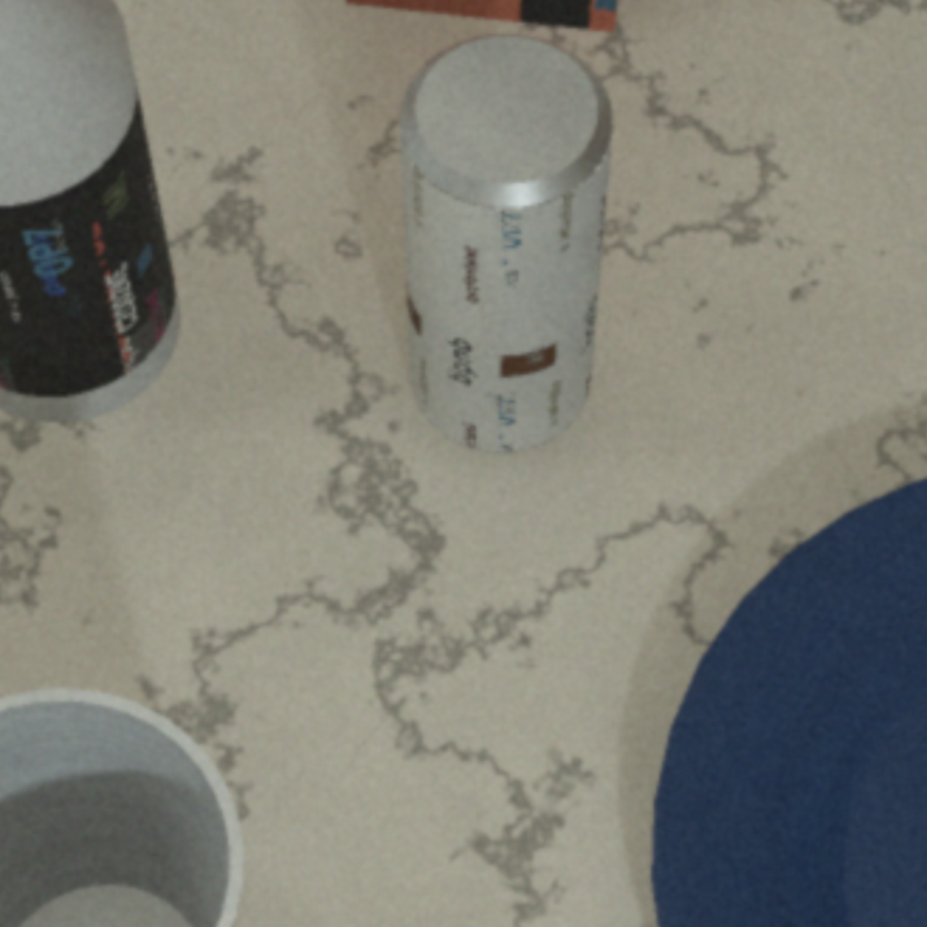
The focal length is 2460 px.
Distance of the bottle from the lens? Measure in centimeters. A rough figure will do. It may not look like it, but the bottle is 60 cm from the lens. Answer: 60 cm
